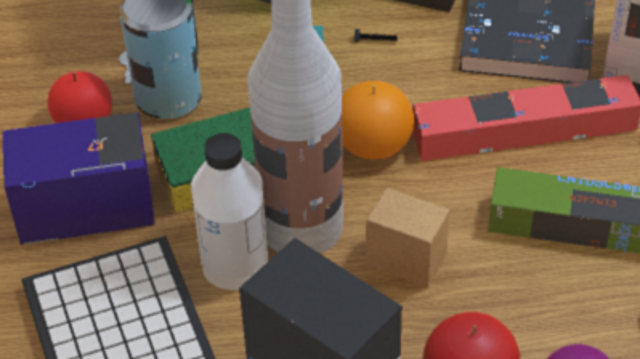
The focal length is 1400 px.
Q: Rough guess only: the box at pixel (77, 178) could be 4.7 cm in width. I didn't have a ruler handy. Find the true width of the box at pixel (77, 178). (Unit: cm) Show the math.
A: Depth ≈ 120.8 cm
Edges: (6, 188), (147, 168)
Size in the image = sqrt((147 - 6)^2 + (188 - 168)^2) = 142 px
Physical size = depth * size in the image / focal length = 120.8 * 142 / 1400 = 12.3 cm
